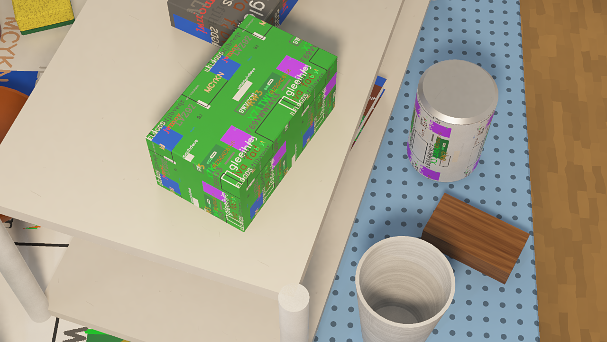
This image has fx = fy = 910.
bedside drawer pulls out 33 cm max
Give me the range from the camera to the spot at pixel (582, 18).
210.7 cm
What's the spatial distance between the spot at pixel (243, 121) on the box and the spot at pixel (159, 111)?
10.7 cm
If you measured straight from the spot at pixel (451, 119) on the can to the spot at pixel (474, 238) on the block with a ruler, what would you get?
11.7 cm
